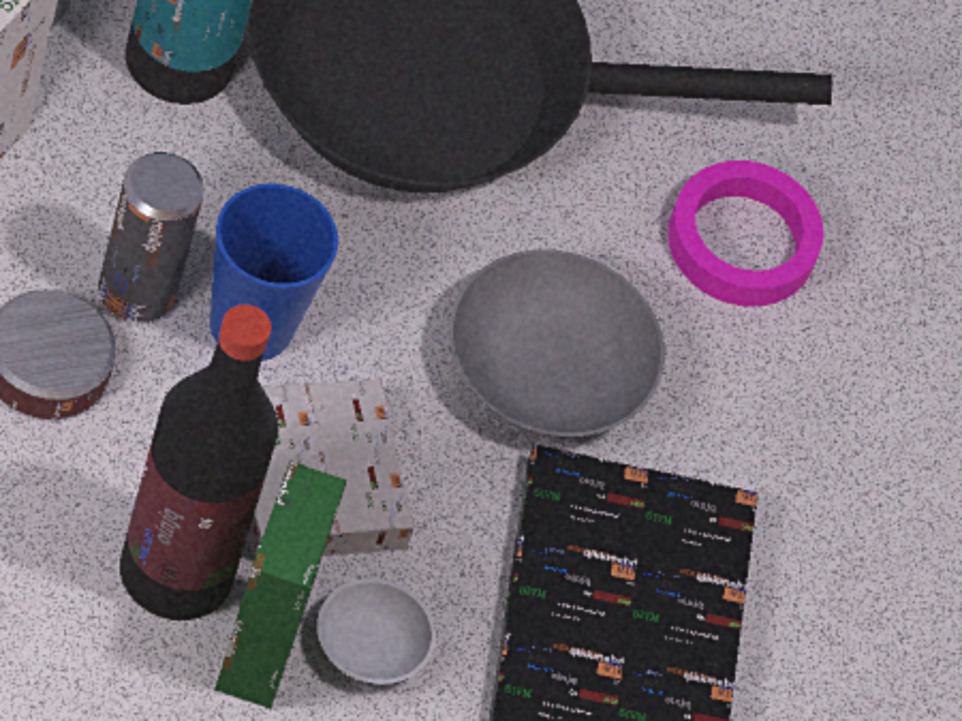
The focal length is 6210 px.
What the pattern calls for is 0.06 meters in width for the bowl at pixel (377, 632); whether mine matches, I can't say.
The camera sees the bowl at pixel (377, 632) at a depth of 4.06 meters.
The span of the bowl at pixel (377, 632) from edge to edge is 0.07 meters.
